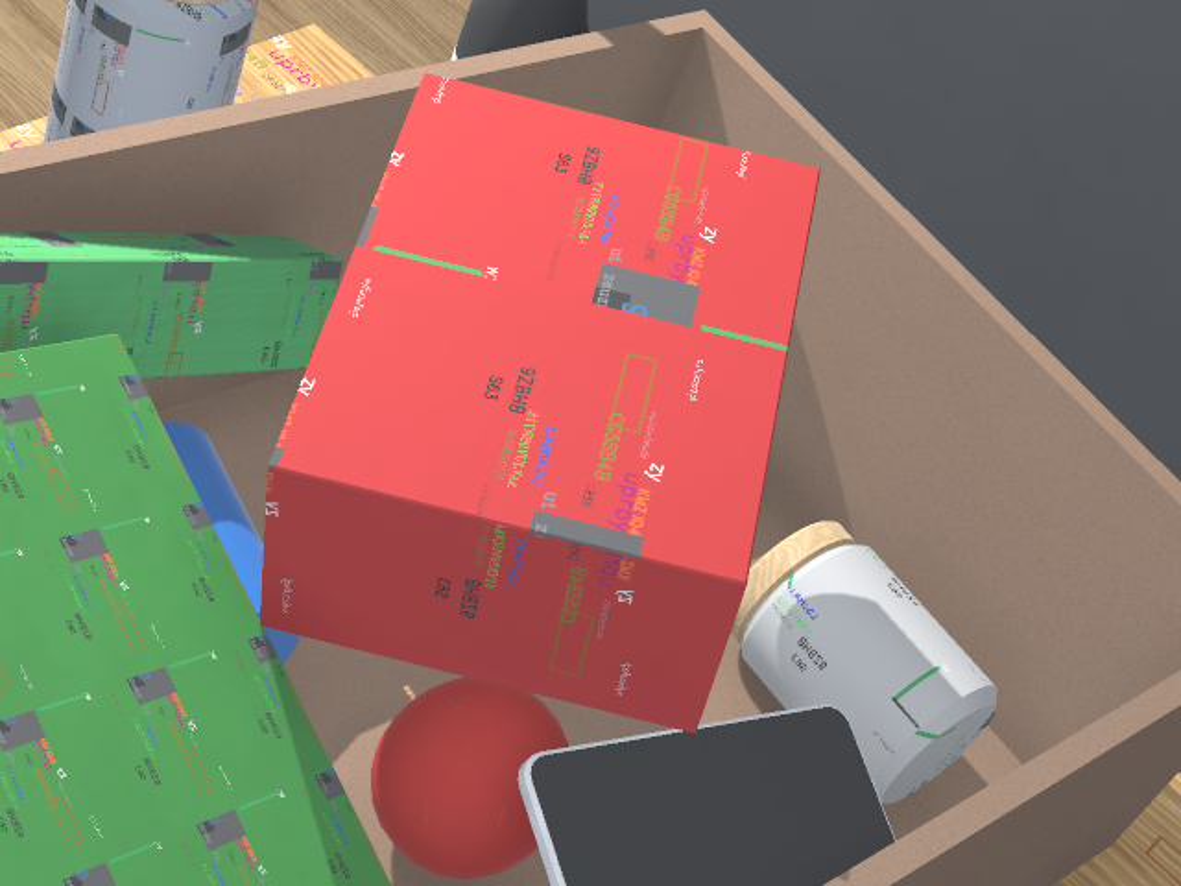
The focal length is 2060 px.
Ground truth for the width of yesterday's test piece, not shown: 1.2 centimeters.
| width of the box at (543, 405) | 15.8 centimeters |
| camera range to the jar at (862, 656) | 87.2 centimeters |
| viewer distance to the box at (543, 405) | 69.7 centimeters |
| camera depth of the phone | 78.9 centimeters |
